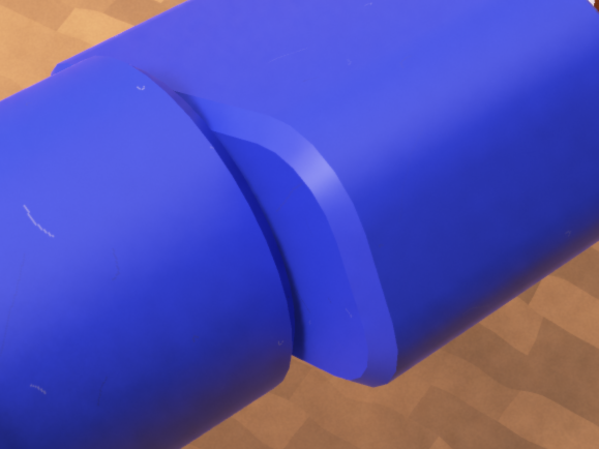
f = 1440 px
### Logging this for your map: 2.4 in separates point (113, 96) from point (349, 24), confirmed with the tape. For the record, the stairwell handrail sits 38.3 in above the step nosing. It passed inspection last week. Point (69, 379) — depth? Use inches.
about 11.5 in

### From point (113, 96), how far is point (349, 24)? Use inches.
2.4 in

